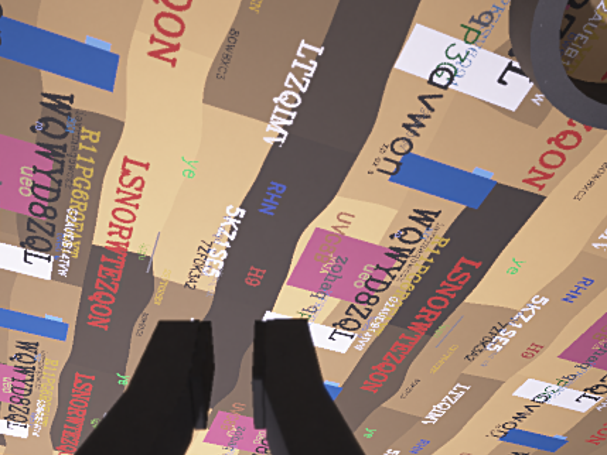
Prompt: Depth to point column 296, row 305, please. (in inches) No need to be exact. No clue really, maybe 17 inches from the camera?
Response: about 12 inches

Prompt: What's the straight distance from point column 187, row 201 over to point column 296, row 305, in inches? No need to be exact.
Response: about 4 inches

